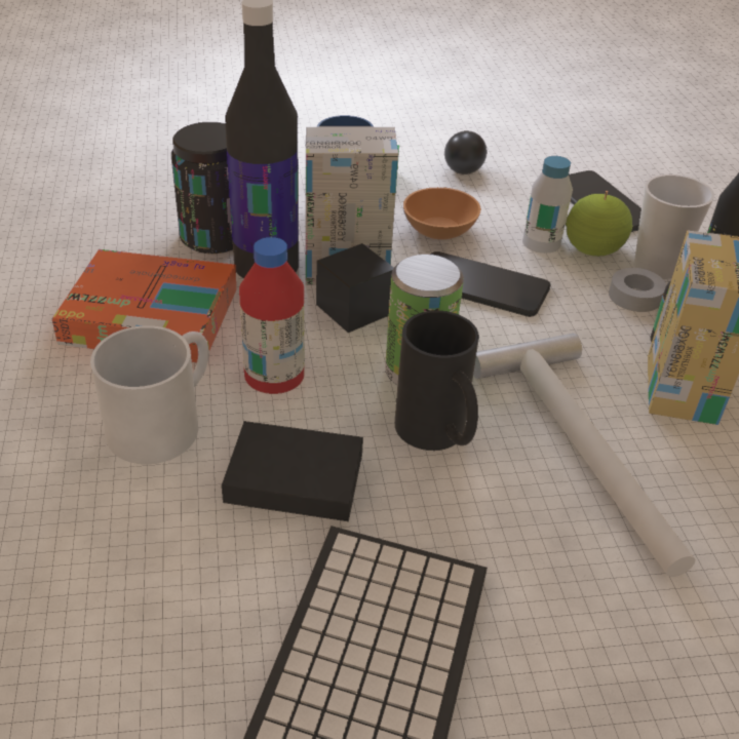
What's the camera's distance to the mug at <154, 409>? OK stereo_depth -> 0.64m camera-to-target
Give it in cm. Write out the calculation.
Depth = 64.0 cm, as given
Answer: 64.0 cm
